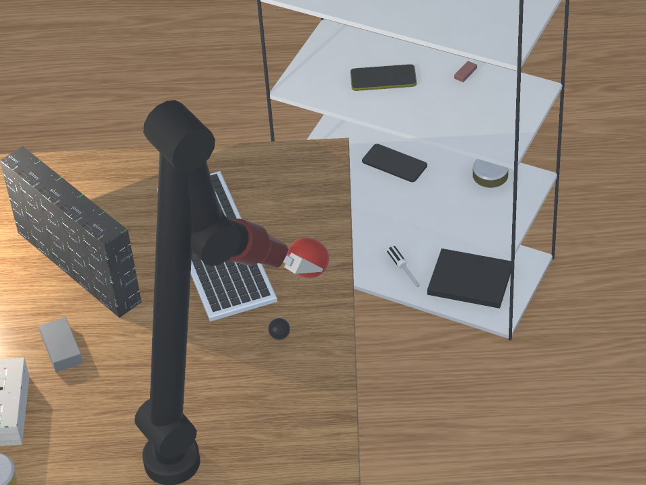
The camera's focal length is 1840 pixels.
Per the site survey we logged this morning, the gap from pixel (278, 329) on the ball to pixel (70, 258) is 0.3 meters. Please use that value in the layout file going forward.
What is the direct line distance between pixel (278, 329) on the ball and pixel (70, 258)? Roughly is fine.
0.3 meters

